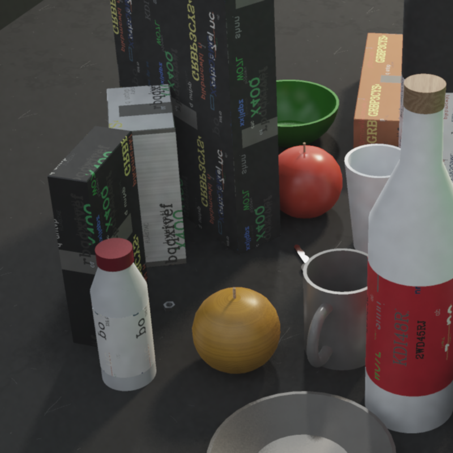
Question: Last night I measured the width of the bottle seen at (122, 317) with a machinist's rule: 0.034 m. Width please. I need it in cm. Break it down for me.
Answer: Real size ~ 3.4 cm (from the question)
There's nothing to calculate: the width is 3.4 cm.
